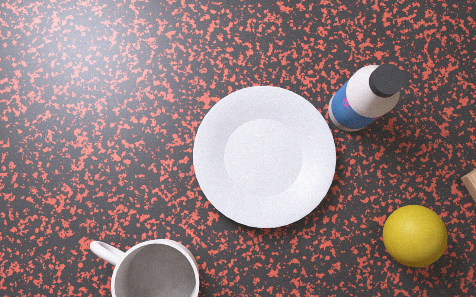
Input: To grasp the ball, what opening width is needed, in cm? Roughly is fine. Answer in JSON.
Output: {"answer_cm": 7}
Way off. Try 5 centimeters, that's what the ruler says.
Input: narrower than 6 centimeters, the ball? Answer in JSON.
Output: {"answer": true}
